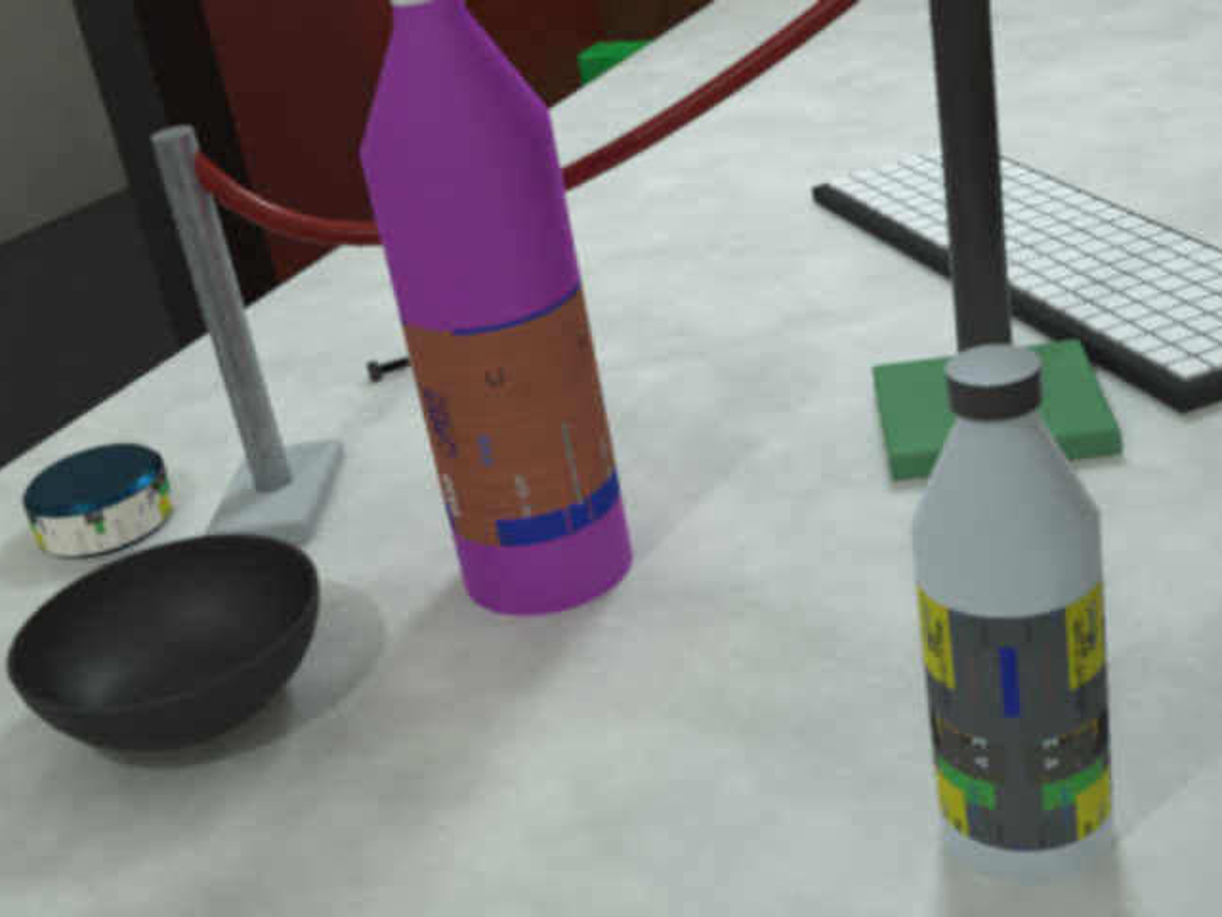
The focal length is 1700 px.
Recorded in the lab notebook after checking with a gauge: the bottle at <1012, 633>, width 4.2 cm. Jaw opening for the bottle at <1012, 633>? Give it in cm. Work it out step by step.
Actual size = 4.2 cm (from the question)
Answer: 4.2 cm
